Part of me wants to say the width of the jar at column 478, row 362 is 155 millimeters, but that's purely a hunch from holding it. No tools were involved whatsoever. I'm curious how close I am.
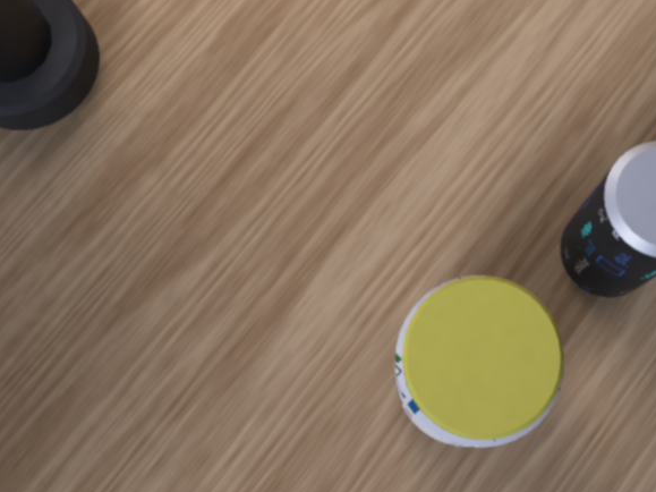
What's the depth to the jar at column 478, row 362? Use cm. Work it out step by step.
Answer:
Actual span ≈ 7.3 cm
Endpoints: (395, 357), (563, 365)
Span in pixels = √((563 − 395)² + (365 − 357)²) = 168 px
Focal length ≈ 1030 px
Distance from the camera = focal length × actual span / span in pixels = 1030 × 7.3 / 168 = 44.8 cm
